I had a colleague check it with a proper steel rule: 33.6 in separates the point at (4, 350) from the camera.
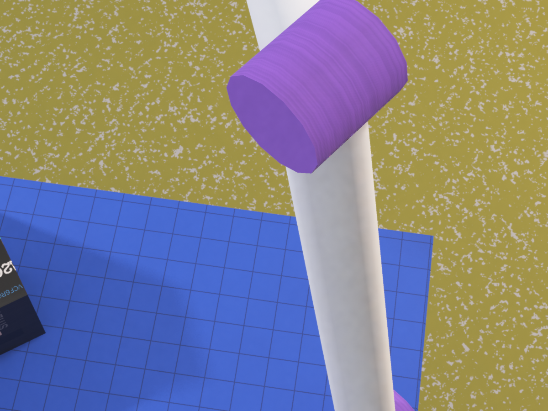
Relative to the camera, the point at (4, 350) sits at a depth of 33.6 in.
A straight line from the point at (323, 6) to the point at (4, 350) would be 20.2 in long.
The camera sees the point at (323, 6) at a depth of 16.9 in.
